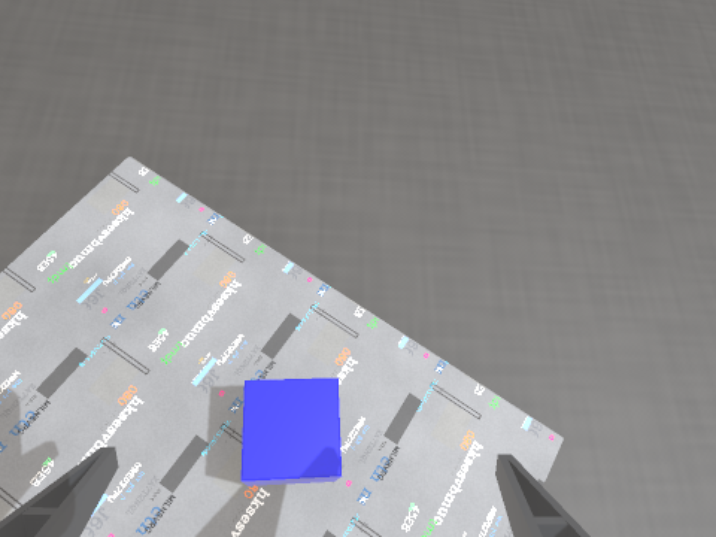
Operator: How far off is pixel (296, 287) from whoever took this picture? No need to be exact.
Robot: Approximately 9 inches
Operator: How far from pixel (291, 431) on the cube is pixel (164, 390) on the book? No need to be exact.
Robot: Approximately 2 inches
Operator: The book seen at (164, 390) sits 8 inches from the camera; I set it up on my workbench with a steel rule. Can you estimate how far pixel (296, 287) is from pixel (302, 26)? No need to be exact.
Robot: Approximately 7 inches
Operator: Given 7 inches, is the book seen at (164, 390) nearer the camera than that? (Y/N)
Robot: N
